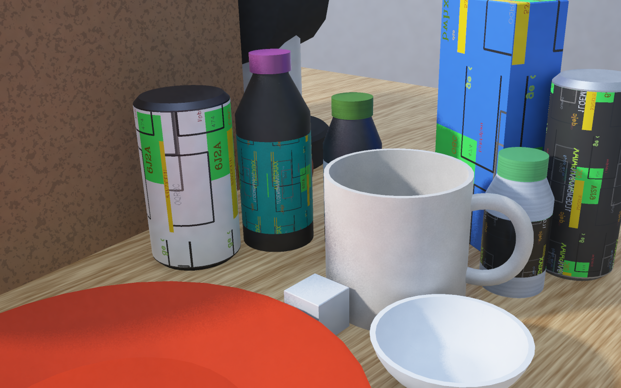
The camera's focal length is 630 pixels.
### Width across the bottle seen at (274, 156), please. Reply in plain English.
The bottle seen at (274, 156): about 2.1 inches.

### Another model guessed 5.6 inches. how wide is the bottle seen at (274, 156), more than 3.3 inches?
No.

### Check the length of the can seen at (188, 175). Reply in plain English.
5.2 inches end to end.

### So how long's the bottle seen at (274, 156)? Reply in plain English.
Approximately 5.9 inches.

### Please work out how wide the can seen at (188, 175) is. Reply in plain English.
Just about 2.5 inches.

